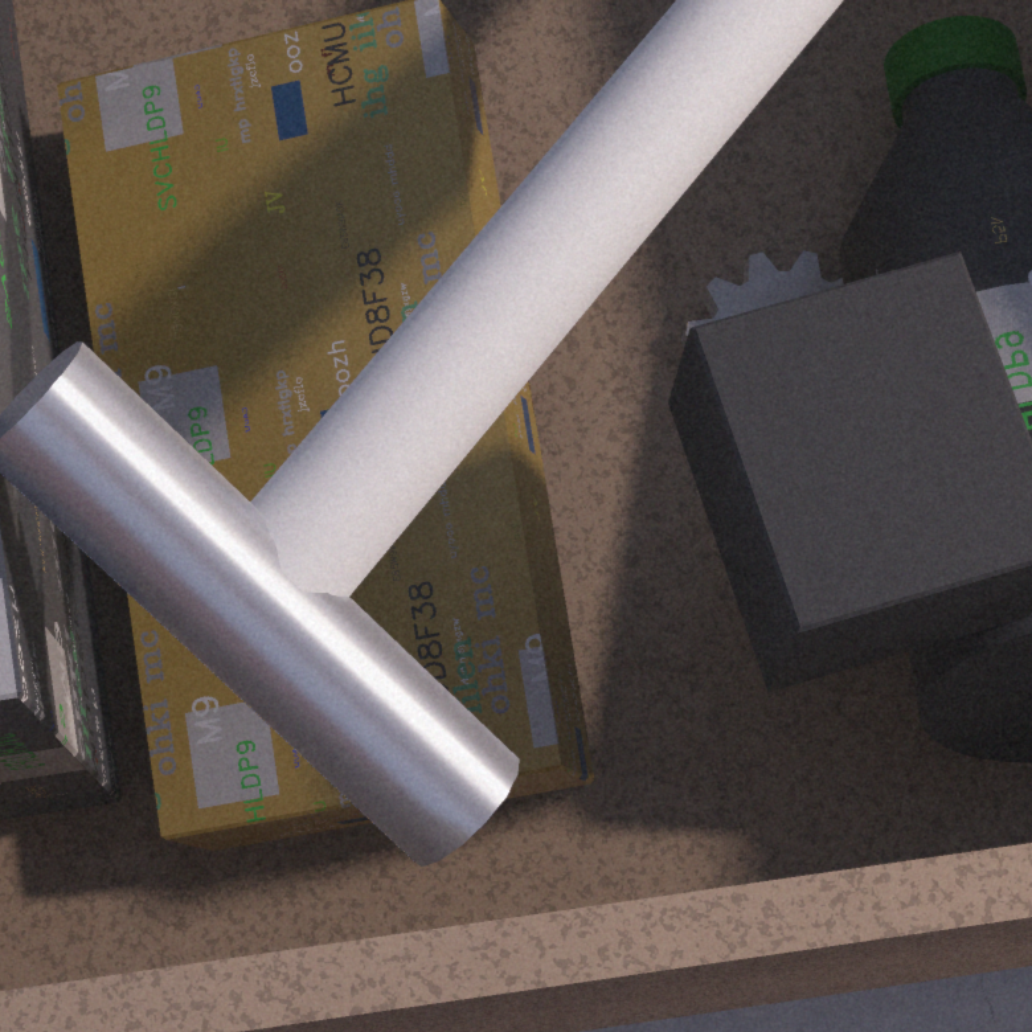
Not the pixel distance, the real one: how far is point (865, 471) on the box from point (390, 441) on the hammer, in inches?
Approximately 3.7 in
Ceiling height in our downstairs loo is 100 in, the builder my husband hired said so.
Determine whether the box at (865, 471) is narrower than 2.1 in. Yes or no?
No
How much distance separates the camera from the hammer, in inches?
Approximately 25 in
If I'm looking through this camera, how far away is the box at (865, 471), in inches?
Approximately 26.2 in
